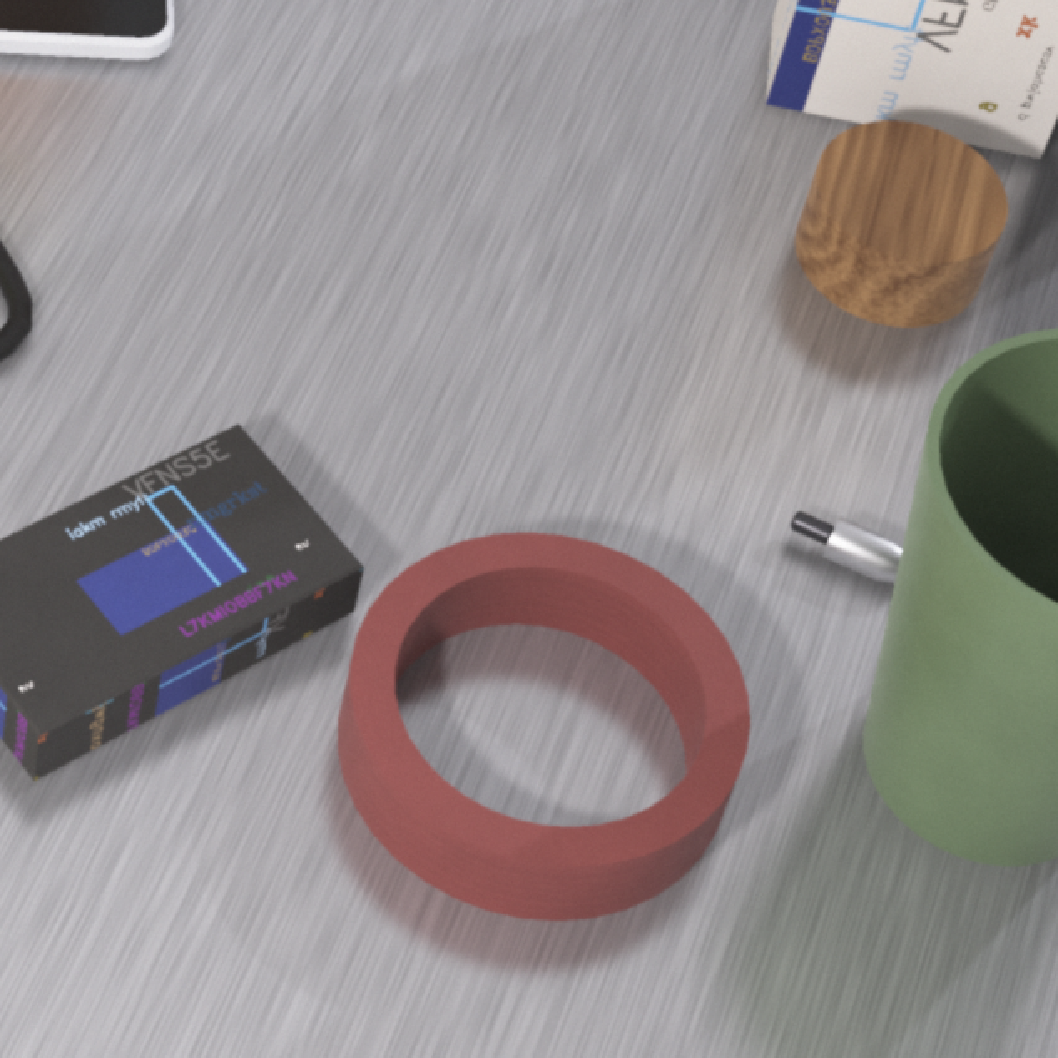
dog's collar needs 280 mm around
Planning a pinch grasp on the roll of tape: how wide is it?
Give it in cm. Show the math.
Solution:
Distance from the camera: about 82.0 cm
Opposite edges: (346, 681), (738, 772)
Size in the image = sqrt((738 - 346)^2 + (772 - 681)^2) = 402 px
Focal length: about 3450 px
Actual size = distance from the camera * size in the image / focal length = 82.0 * 402 / 3450 = 9.6 cm
